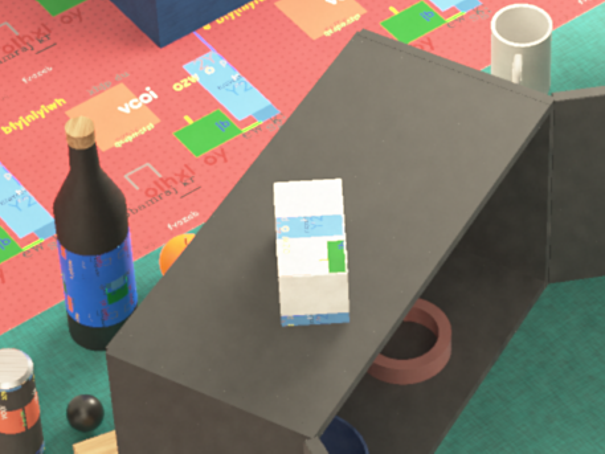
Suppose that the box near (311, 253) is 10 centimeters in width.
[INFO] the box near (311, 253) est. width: 10 centimeters
